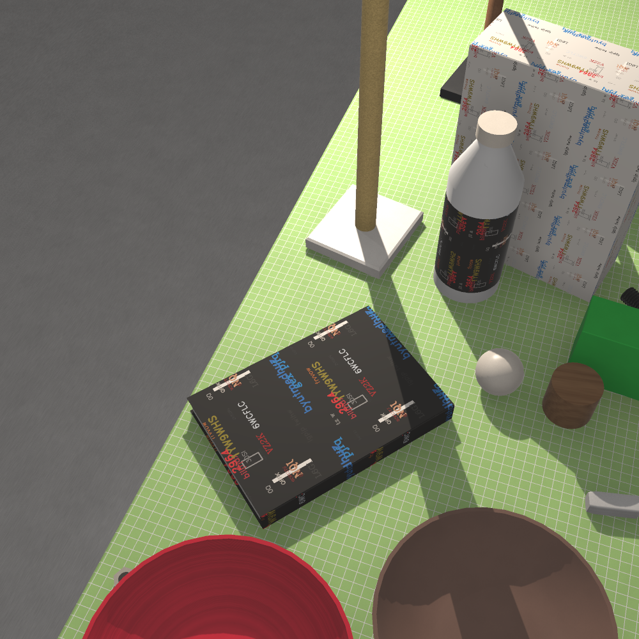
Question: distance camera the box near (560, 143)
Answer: 630 mm

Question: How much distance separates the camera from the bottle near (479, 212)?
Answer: 641 mm

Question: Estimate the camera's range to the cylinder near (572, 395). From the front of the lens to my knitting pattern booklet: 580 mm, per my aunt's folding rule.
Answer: 625 mm

